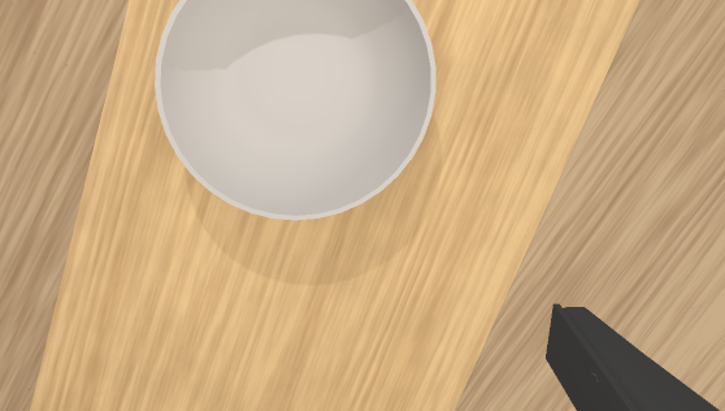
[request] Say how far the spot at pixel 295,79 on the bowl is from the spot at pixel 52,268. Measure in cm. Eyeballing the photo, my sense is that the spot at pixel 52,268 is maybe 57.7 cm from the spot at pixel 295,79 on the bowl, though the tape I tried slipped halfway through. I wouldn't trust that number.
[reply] 20.1
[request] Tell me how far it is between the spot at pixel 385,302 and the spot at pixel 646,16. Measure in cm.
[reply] 25.6
